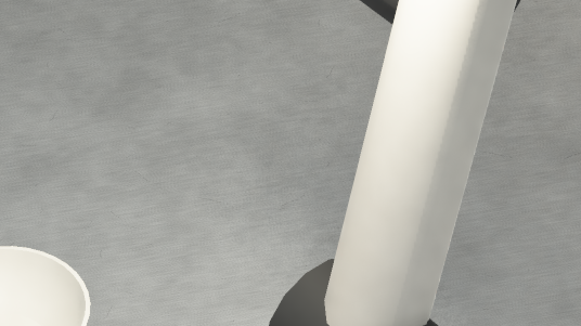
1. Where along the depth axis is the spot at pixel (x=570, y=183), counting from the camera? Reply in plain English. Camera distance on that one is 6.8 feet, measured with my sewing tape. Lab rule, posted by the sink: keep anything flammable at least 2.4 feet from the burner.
The depth is 6.8 feet.
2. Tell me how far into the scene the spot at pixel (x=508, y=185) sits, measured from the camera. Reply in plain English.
Depth: 6.8 feet.
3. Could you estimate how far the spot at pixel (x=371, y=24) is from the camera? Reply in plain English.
The camera is 7.2 feet from the spot at pixel (x=371, y=24).
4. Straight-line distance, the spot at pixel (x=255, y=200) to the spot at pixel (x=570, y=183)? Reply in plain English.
0.7 feet
